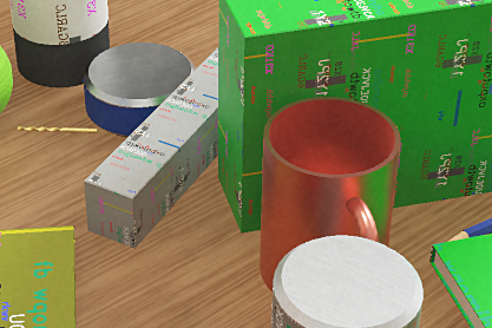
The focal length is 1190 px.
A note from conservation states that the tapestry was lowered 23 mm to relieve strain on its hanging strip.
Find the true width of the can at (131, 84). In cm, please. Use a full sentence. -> In reality, the can at (131, 84) is 8.3 cm wide.
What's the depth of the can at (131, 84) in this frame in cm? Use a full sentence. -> The camera is separated from the can at (131, 84) by 87.1 cm.
